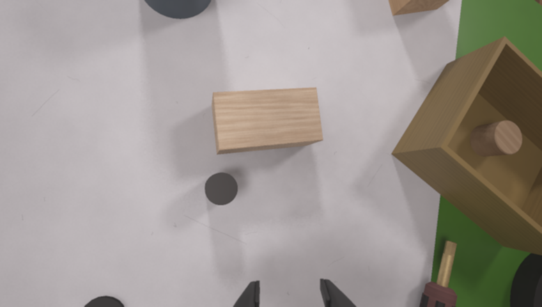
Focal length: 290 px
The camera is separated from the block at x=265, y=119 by 6.7 inches.
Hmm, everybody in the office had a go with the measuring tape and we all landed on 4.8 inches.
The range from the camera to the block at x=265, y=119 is 4.8 inches.
